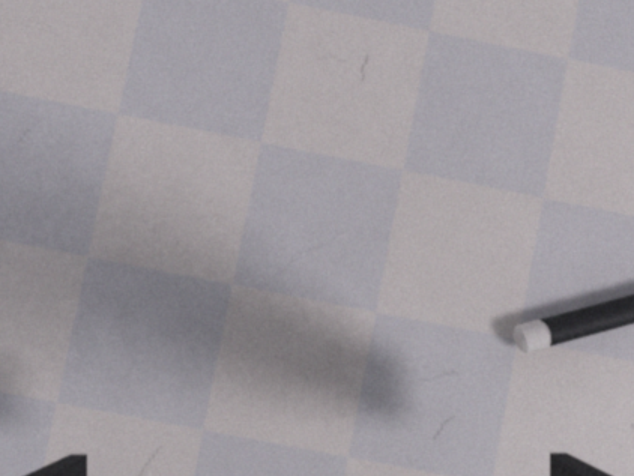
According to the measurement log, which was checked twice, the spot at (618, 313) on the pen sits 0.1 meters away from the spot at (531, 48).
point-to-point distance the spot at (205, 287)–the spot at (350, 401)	0.066 meters
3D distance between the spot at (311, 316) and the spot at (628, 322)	0.111 meters
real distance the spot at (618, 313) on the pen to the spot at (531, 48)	0.1 meters
